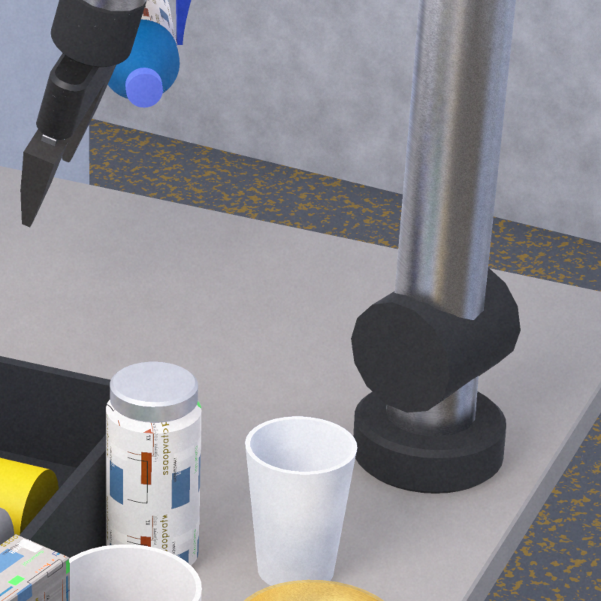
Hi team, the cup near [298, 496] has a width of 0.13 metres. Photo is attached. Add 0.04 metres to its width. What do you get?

0.17 metres.

